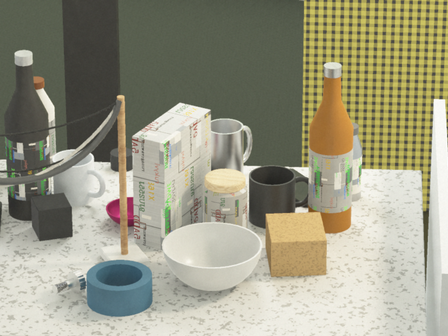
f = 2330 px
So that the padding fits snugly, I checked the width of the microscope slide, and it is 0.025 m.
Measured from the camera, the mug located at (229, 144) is 4.2 m away.
